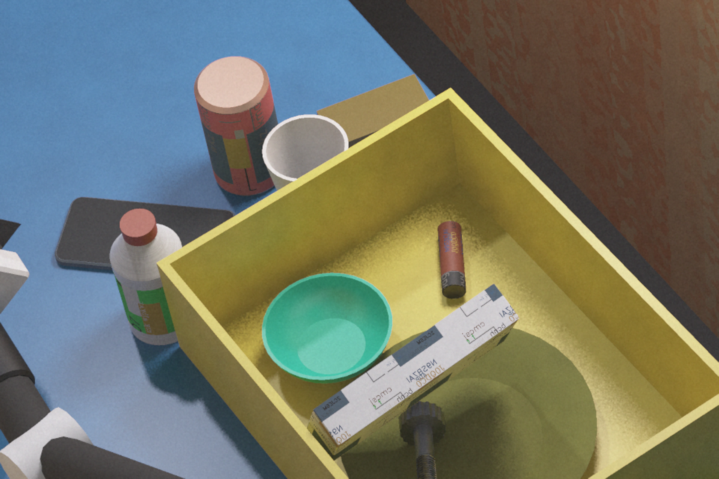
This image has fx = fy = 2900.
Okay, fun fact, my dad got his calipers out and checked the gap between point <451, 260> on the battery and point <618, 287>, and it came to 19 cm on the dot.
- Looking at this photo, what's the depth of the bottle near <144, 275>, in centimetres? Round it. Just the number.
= 248
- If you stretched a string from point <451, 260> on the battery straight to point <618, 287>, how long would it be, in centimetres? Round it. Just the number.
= 19
